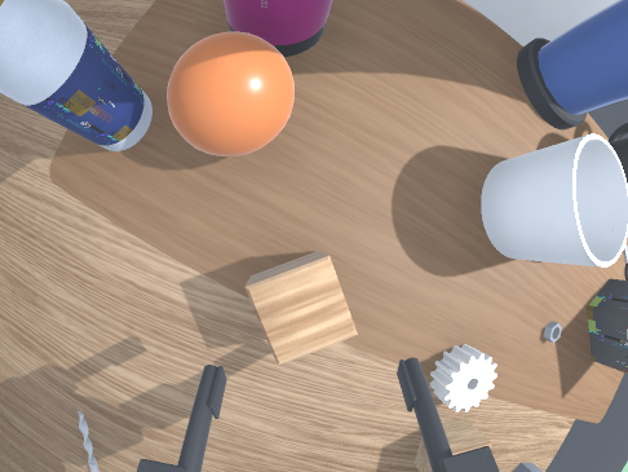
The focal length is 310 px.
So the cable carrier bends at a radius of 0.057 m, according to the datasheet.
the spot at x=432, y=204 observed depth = 0.194 m
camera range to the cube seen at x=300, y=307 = 0.141 m
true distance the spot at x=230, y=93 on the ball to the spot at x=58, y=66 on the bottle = 0.074 m
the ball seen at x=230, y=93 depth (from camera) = 0.116 m
